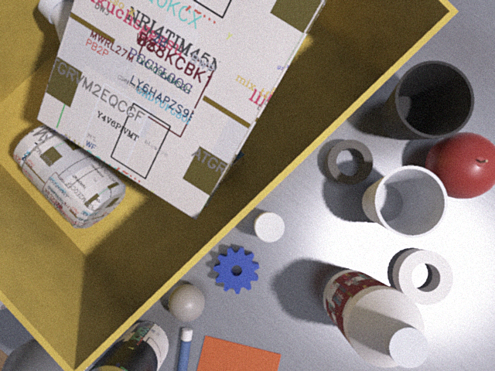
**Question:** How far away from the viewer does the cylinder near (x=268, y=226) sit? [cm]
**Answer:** 41.5

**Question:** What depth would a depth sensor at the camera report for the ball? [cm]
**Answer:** 41.7

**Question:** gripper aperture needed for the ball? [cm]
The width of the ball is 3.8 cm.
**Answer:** 3.8

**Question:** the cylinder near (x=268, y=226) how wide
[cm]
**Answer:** 3.2

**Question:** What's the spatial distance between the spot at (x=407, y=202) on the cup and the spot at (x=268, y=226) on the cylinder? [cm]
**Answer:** 16.7

